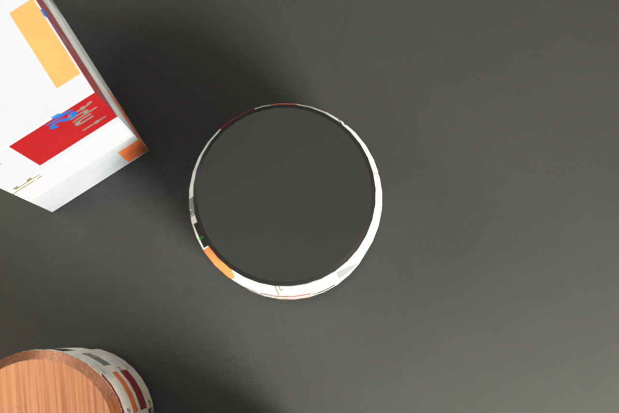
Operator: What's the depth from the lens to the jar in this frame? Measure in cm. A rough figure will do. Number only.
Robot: 57
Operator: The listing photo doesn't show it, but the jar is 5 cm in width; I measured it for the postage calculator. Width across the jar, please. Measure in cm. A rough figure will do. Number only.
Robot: 5
